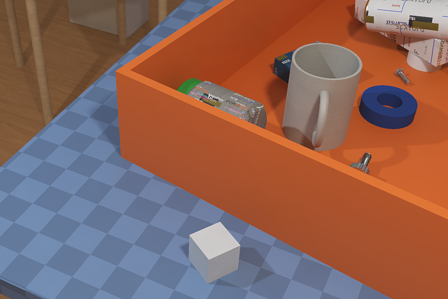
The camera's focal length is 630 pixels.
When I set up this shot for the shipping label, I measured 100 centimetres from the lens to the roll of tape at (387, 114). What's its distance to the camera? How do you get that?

Distance from the camera ≈ 100.0 cm (as stated)
So the depth is 100.0 cm.
